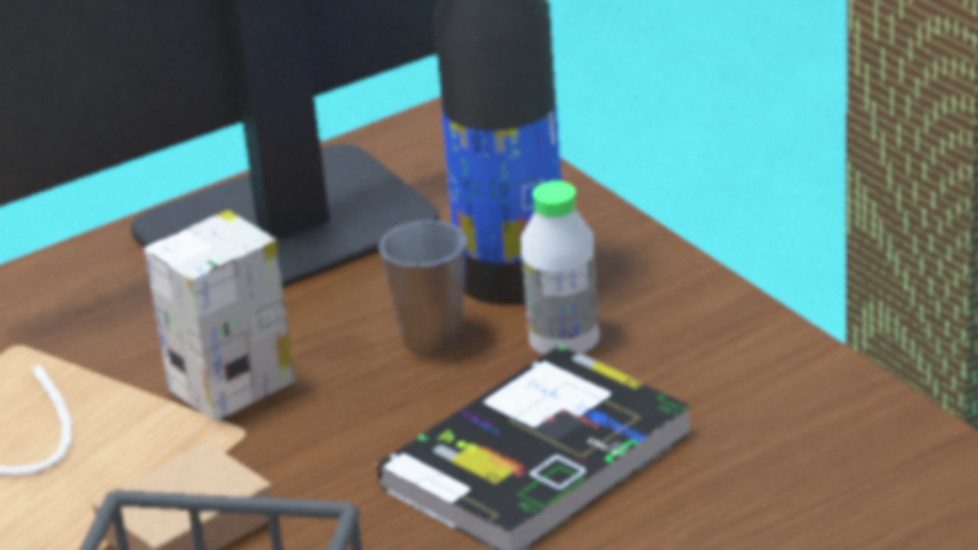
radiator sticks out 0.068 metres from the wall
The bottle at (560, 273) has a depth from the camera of 2 metres.
